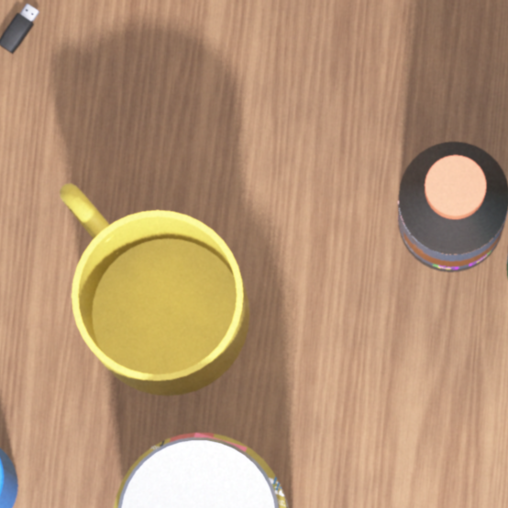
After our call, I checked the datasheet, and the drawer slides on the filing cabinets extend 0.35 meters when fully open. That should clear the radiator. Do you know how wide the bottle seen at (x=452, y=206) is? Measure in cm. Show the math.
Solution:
Depth: about 194.2 cm
Endpoints: (397, 200), (506, 213)
Span in the image = sqrt((506 - 397)^2 + (213 - 200)^2) = 110 px
Focal length: about 3870 px
True span = depth * span in the image / focal length = 194.2 * 110 / 3870 = 5.5 cm
